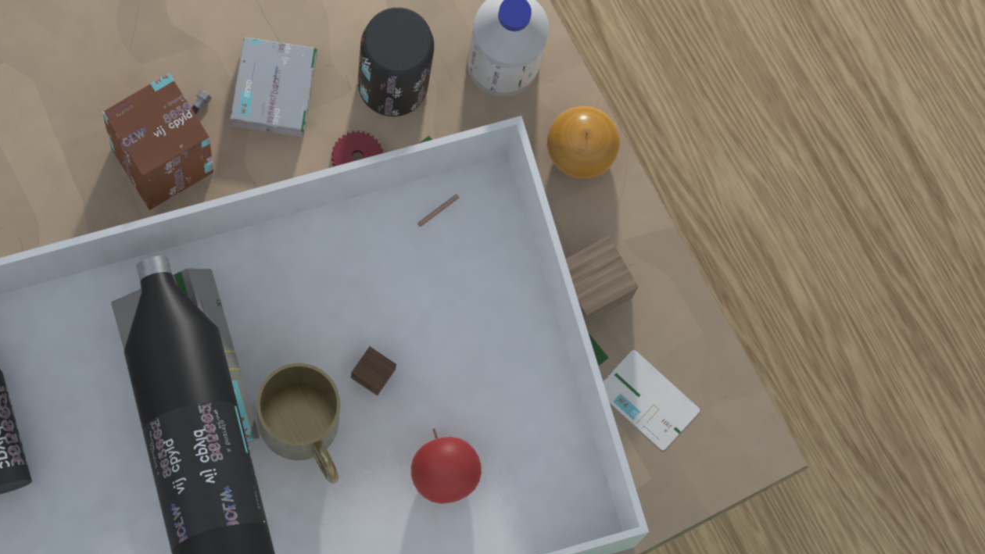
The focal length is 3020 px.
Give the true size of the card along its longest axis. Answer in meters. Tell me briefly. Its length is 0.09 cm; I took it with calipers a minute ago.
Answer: Roughly 0.09 m. The 0.09 cm figure must have the wrong number or unit.
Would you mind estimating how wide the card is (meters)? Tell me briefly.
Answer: It measures about 0.05 m.
